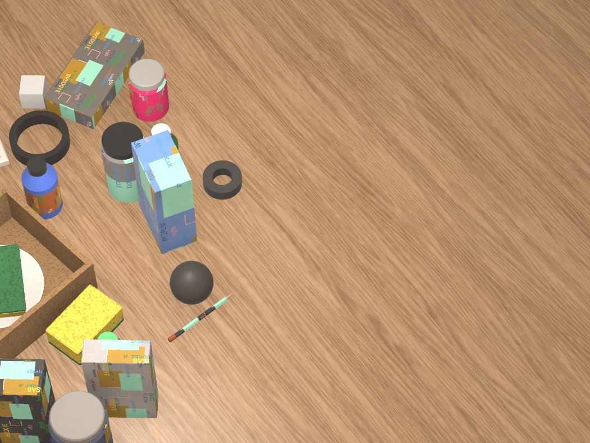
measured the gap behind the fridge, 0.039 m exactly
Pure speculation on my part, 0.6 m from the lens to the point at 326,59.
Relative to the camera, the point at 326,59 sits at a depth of 2.9 m.
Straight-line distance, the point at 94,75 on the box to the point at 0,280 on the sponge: 0.4 m.
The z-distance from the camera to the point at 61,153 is 2.7 m.
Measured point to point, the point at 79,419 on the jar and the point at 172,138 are 0.5 m apart.
